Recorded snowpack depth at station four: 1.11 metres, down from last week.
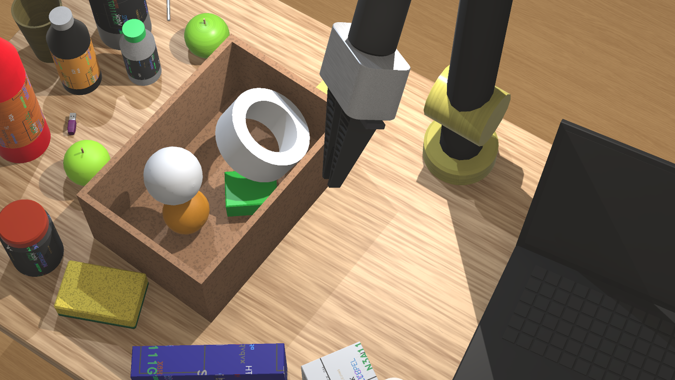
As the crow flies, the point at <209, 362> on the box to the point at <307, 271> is 0.21 metres.
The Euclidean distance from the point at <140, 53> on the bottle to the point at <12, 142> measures 0.21 metres.
